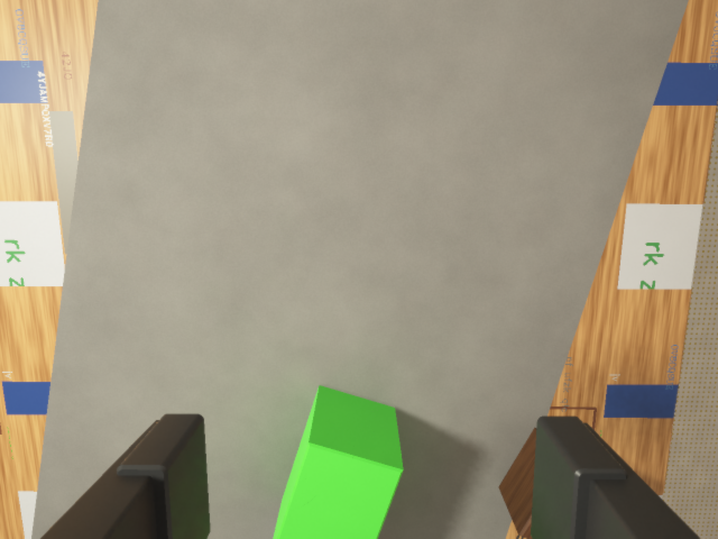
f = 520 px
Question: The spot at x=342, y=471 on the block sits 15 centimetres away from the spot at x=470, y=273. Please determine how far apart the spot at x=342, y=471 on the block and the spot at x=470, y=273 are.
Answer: 15 centimetres.

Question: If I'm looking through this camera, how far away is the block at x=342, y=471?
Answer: Roughly 29.3 centimetres.

